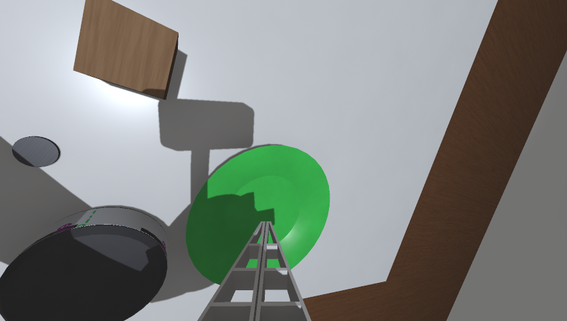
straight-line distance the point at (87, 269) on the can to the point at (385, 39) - 14.1 inches
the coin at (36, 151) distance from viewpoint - 4.9 inches
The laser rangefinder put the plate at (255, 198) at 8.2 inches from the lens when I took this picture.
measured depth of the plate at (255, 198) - 8.2 inches
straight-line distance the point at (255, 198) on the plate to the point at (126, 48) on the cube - 6.1 inches
